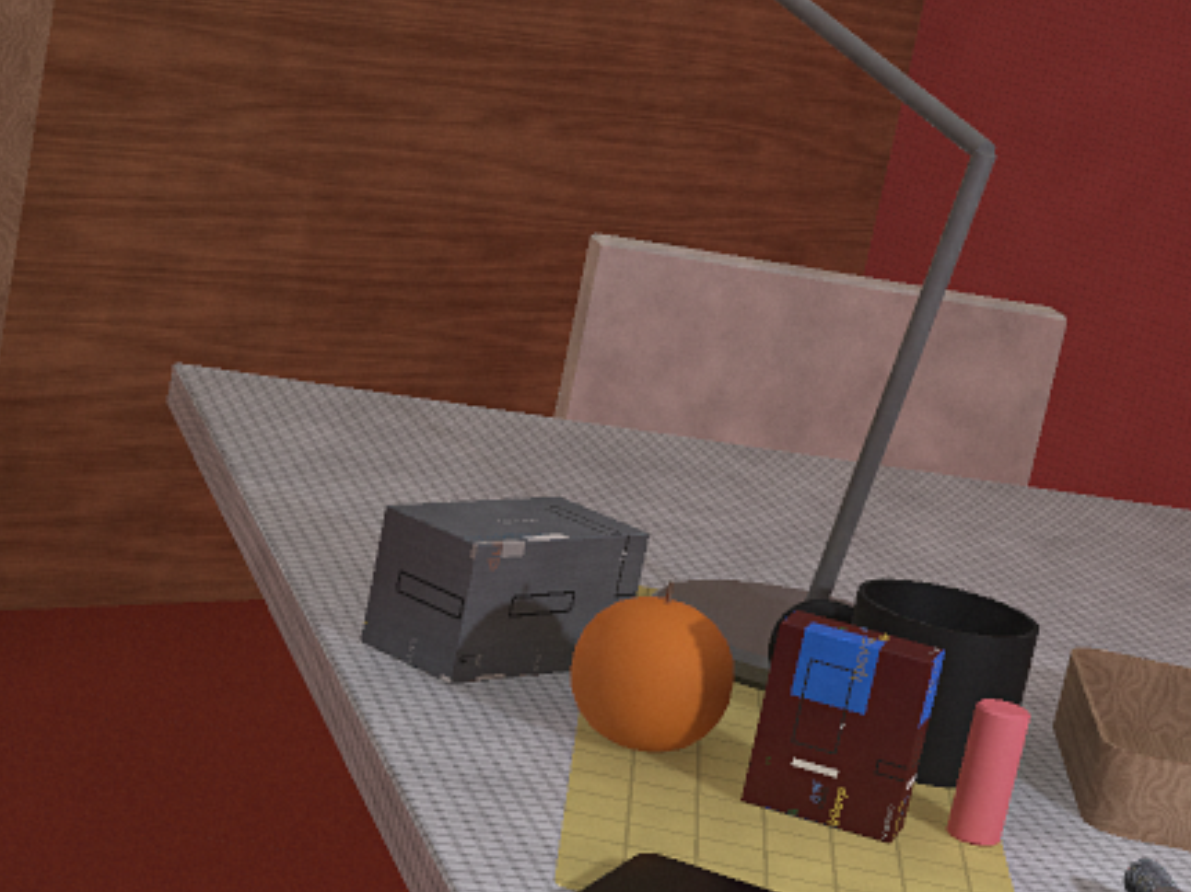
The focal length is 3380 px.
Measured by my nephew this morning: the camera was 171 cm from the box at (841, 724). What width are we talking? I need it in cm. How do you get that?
Depth: about 171.0 cm, as given
Edge pixels: (763, 706), (921, 746)
Apparent size = sqrt((921 - 763)^2 + (746 - 706)^2) = 163 px
True size = depth * apparent size / focal length = 171.0 * 163 / 3380 = 8.2 cm
